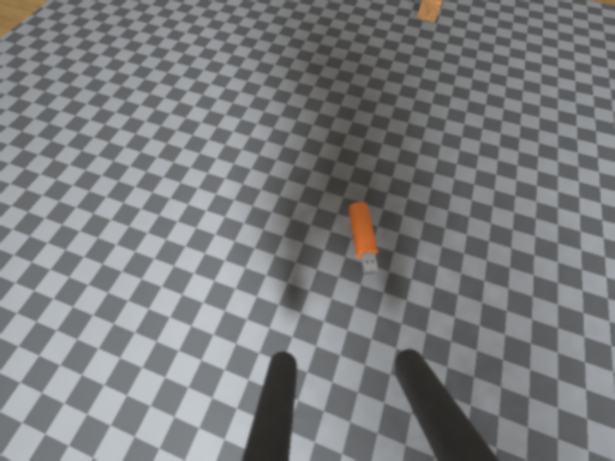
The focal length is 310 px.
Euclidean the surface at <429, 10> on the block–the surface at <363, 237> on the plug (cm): 26.6
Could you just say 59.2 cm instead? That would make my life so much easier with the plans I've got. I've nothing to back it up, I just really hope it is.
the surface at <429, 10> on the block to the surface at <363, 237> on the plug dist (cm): 26.6
